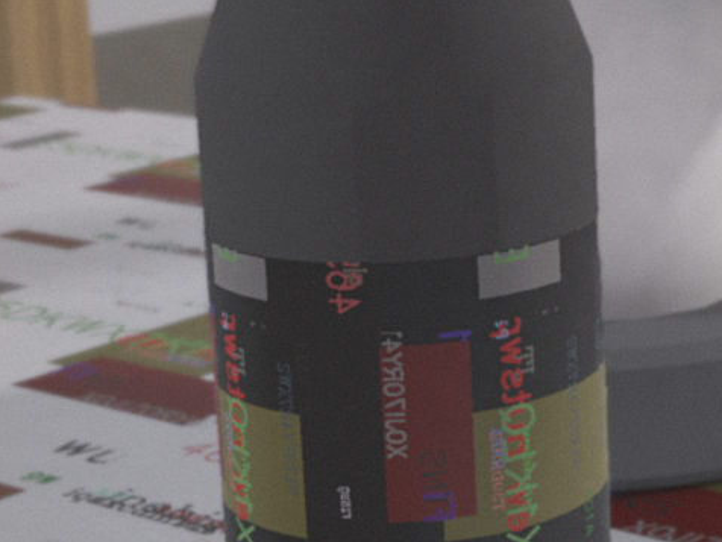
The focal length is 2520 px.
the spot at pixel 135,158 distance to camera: 103.7 cm
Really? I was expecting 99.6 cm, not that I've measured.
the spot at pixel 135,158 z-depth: 103.7 cm
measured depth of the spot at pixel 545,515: 37 cm
